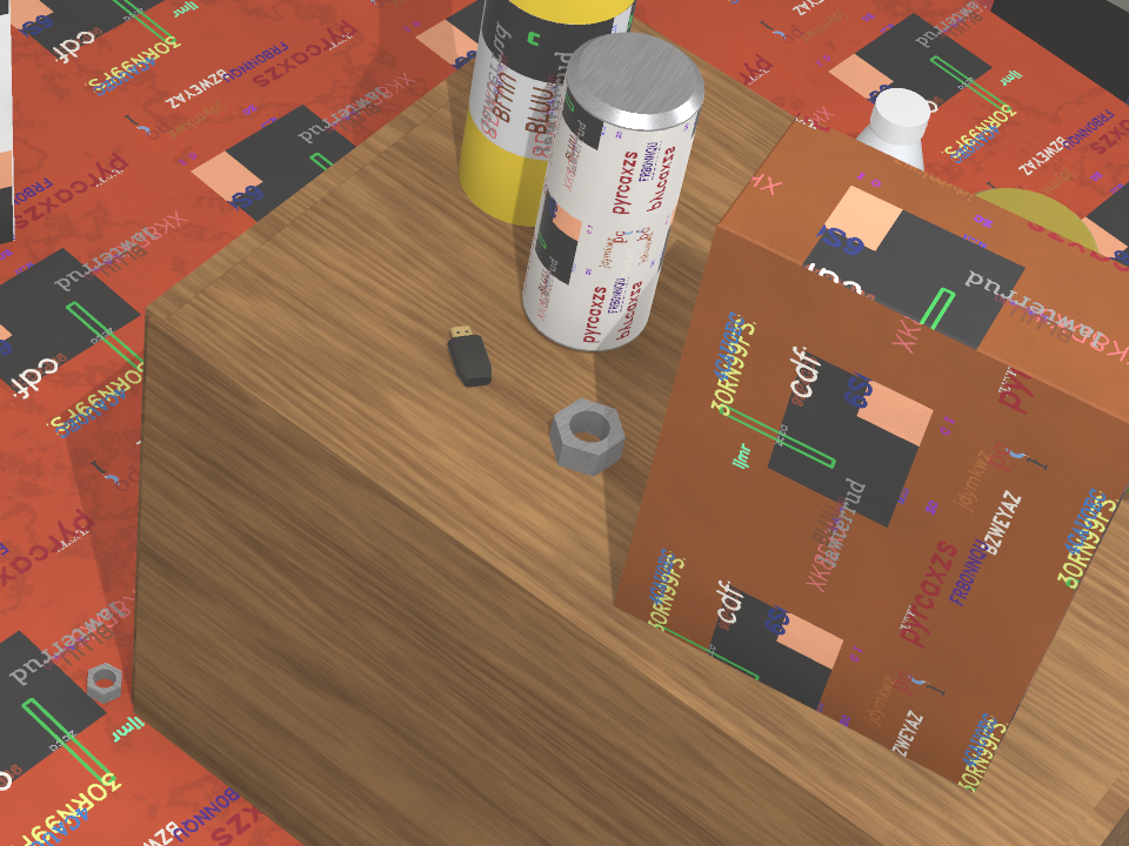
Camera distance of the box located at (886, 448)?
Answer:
34.6 in.
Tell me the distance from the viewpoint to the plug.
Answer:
42 in.
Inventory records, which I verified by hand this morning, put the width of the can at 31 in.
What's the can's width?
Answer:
31 in can't be right. It looks like about 2 in.
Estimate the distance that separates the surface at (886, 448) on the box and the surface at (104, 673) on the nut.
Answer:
21.2 in.
